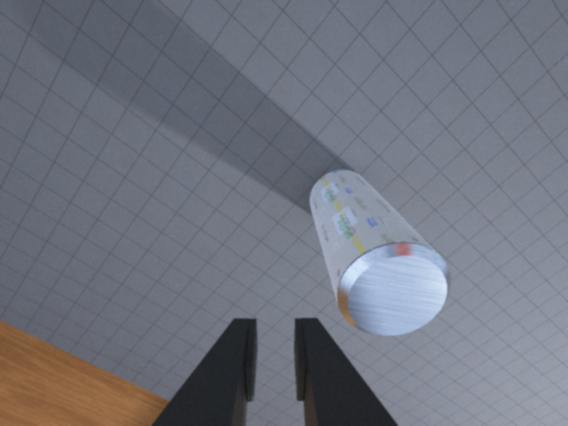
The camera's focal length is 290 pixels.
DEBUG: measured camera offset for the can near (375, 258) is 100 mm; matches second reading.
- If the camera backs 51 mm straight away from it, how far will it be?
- 151 mm
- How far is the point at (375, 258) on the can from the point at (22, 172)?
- 235 mm
